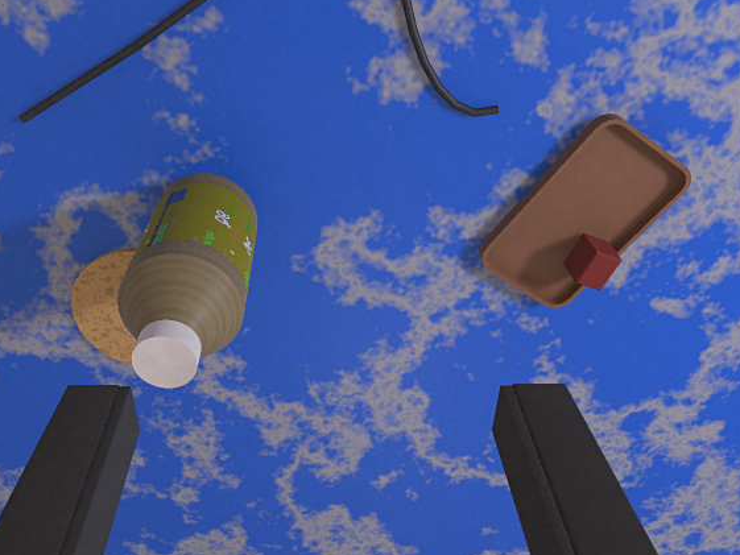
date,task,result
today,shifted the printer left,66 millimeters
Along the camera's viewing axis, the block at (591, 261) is 425 millimeters out.
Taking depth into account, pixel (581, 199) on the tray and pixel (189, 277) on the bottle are 250 millimeters apart.
